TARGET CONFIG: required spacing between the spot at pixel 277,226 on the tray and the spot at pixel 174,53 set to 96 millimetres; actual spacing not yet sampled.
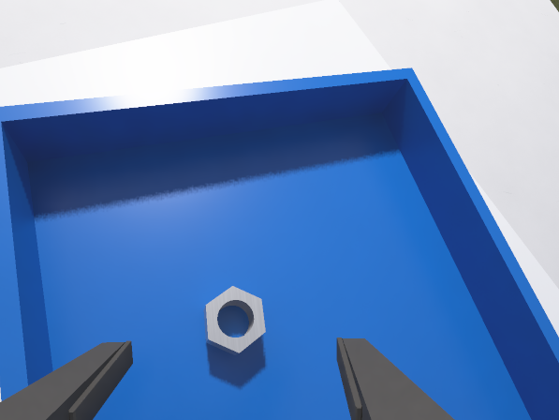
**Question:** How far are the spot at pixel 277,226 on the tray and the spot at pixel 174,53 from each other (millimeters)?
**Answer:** About 131 millimetres.

